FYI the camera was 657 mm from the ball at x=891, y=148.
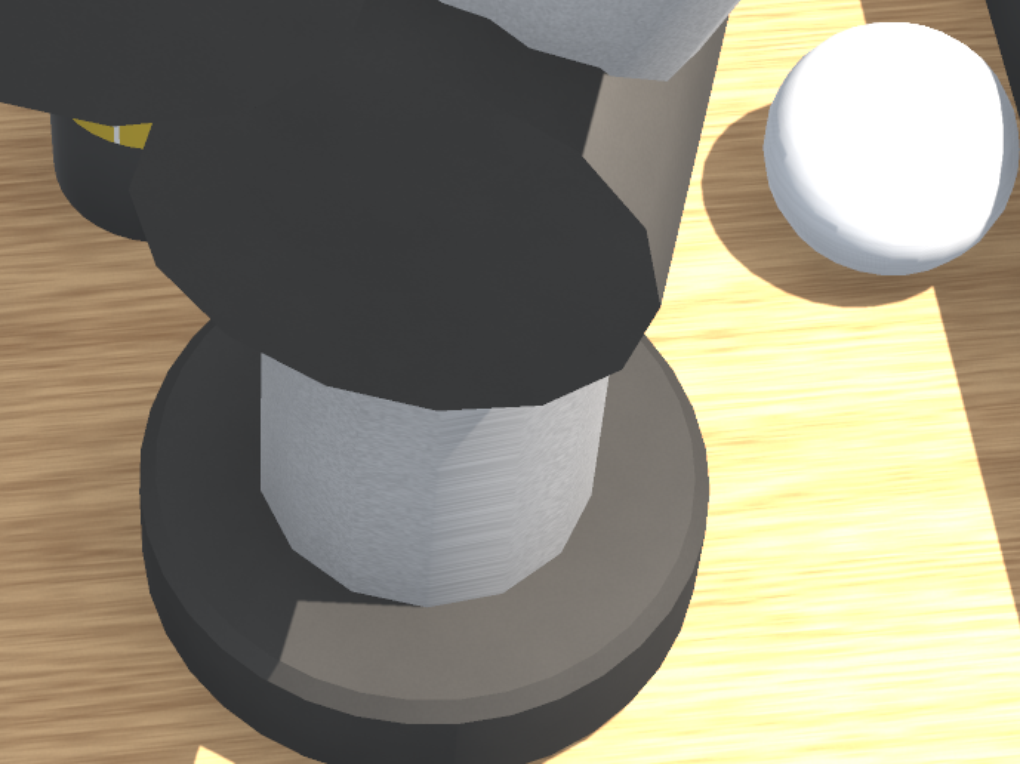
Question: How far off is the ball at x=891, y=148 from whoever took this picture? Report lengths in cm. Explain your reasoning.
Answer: Distance from the camera ≈ 65.7 cm (from the question)
Answer: 65.7 cm
